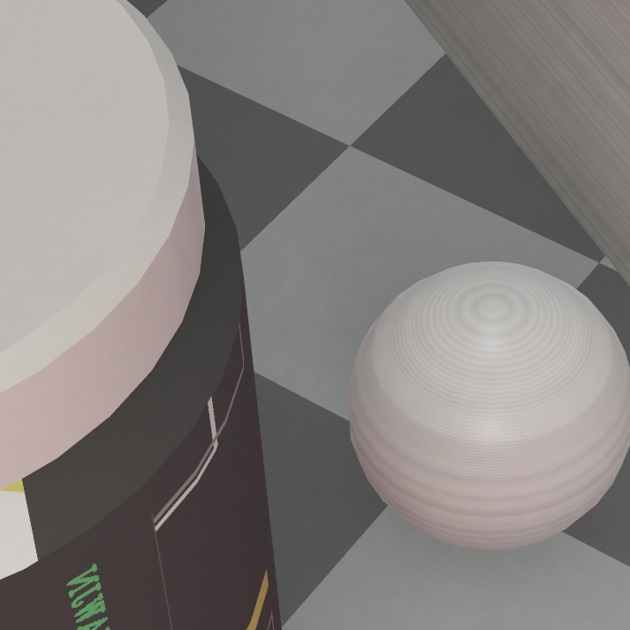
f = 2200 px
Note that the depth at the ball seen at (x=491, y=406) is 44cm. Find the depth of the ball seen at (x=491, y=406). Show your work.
Depth ≈ 44.0 cm (as stated)
There's nothing to calculate: the depth is 44.0 cm.
